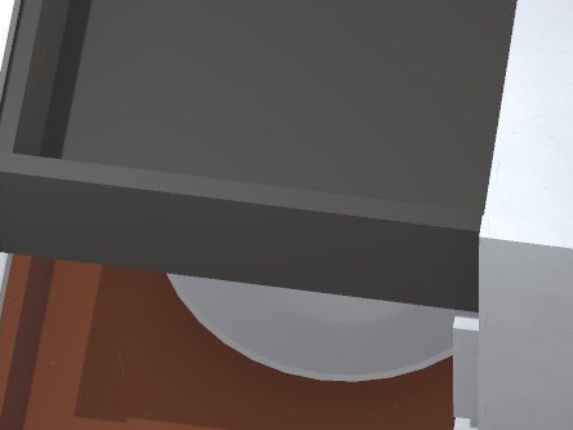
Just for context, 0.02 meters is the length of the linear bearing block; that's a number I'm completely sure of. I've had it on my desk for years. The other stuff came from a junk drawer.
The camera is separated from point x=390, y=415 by 2.44 meters.
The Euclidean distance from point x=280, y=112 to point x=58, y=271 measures 0.31 meters.
